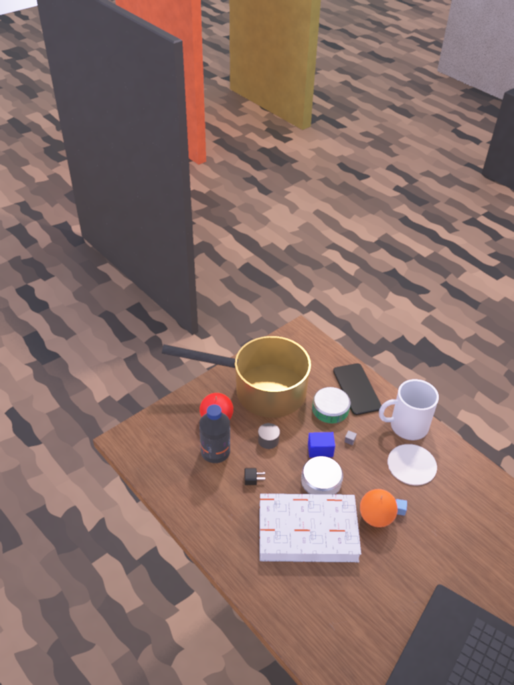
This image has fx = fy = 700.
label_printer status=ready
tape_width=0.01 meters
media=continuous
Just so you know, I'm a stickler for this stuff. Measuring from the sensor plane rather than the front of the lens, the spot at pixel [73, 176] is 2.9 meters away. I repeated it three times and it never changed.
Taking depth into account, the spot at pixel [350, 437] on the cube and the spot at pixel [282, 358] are 0.3 meters apart.
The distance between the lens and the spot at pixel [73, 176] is 2.9 meters.
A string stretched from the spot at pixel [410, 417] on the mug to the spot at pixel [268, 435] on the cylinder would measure 0.3 meters.
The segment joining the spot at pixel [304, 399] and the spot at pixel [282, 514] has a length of 0.3 meters.
